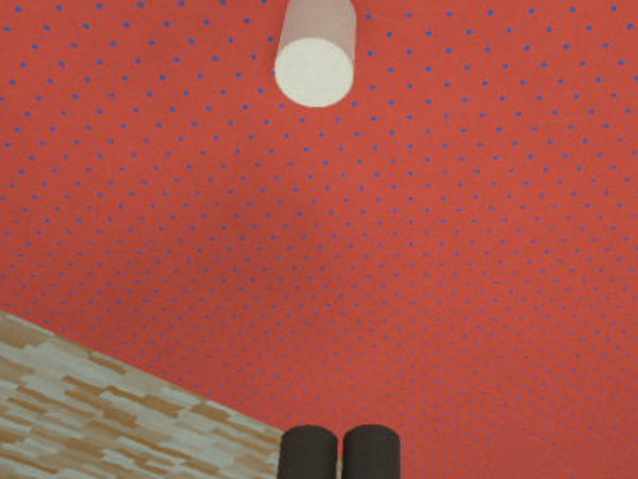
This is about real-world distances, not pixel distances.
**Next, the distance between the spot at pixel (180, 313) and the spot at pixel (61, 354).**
151 cm

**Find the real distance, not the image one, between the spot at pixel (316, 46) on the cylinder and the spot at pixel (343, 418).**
45 cm

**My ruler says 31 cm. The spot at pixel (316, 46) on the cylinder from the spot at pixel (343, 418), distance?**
31 cm

